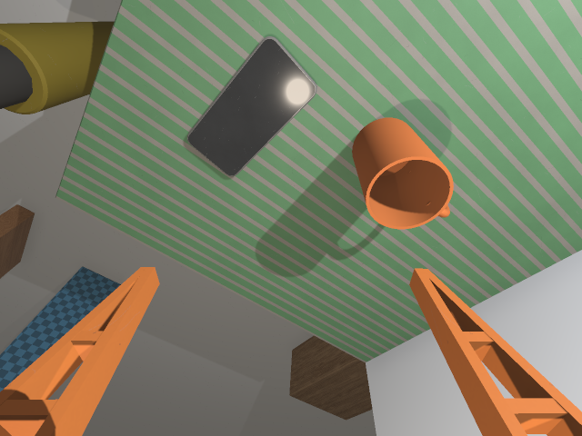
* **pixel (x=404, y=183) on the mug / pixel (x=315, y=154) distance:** 114 mm
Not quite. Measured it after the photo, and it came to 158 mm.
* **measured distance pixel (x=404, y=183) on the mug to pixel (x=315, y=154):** 158 mm
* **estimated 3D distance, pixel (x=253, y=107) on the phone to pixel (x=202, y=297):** 1929 mm
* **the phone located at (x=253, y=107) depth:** 462 mm
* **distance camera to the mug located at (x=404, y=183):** 478 mm
